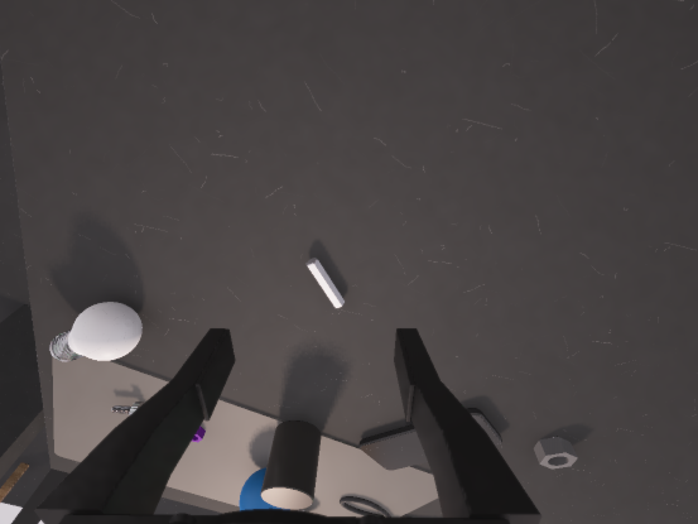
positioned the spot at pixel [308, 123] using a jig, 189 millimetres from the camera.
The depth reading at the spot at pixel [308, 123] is 189 millimetres.
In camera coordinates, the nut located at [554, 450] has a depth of 342 millimetres.
